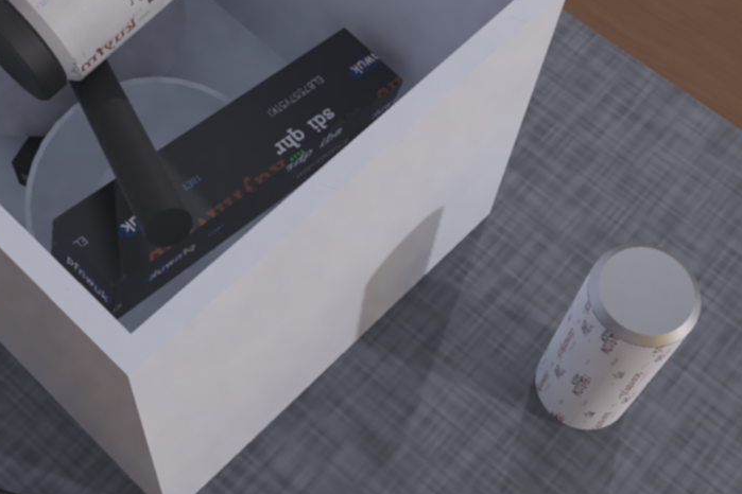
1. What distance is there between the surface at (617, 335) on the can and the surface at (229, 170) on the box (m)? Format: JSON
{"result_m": 0.2}
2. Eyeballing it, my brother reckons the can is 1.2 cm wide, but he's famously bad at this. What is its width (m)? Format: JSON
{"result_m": 0.05}
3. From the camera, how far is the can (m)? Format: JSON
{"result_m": 0.566}
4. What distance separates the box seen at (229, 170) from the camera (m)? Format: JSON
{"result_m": 0.603}
